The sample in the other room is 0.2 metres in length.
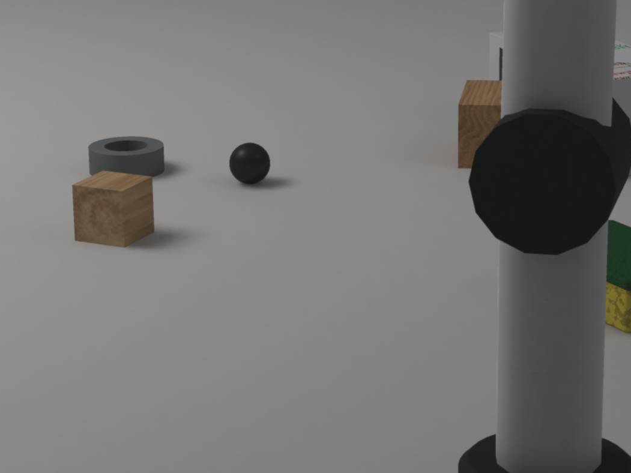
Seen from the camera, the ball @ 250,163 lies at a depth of 1.46 metres.
